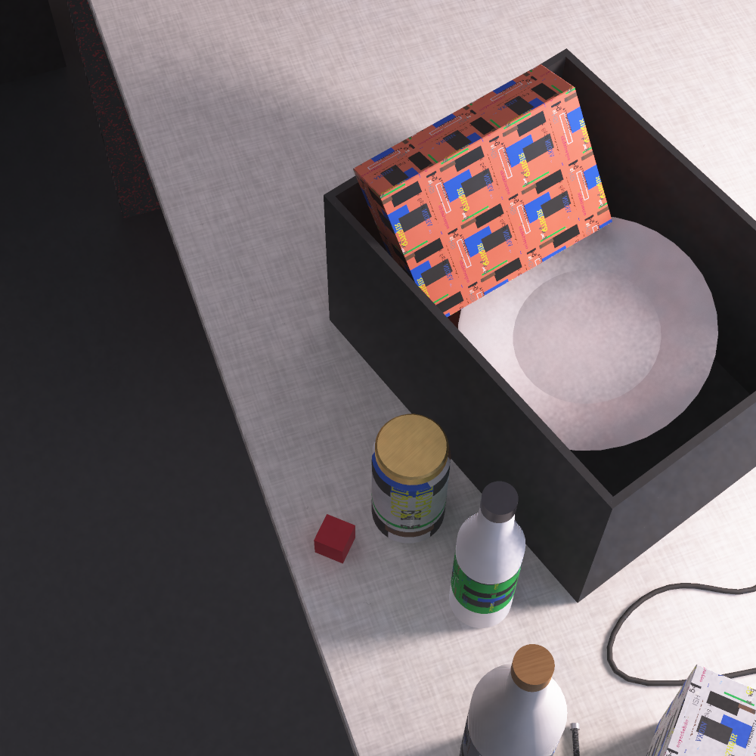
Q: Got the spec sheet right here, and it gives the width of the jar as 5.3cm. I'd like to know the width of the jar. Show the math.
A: Physical span: about 5.3 cm, as given
No estimate is needed, so the answer is 5.3 cm.
